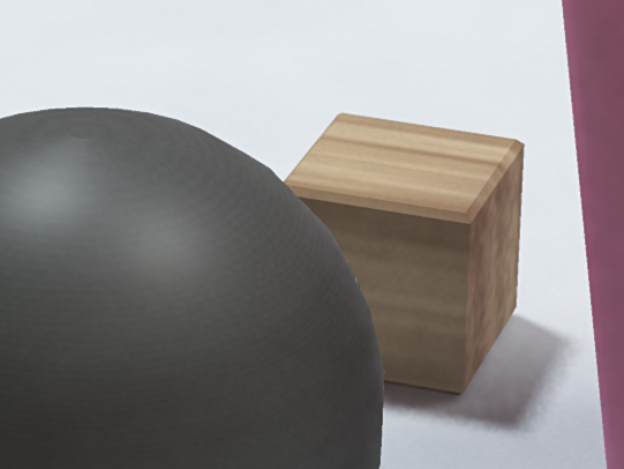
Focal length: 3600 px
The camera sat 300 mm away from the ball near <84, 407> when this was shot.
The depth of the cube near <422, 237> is 380 mm.
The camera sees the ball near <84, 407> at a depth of 300 mm.
